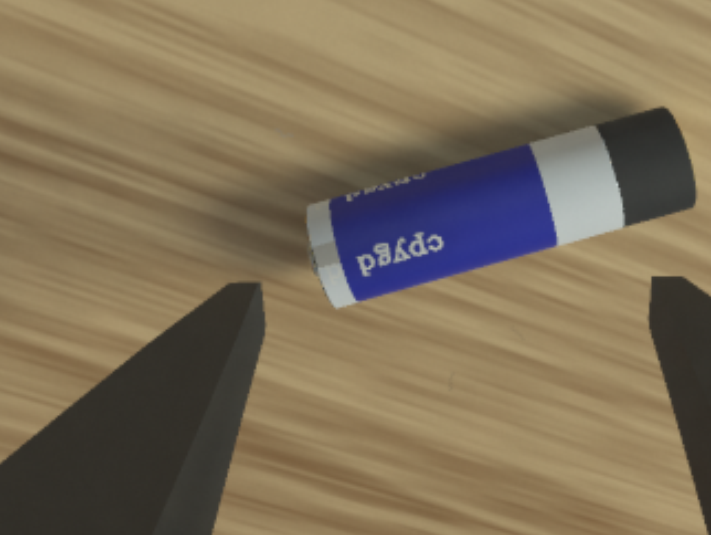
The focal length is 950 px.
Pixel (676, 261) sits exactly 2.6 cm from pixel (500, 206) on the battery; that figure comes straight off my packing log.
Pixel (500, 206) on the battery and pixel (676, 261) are 2.6 cm apart.
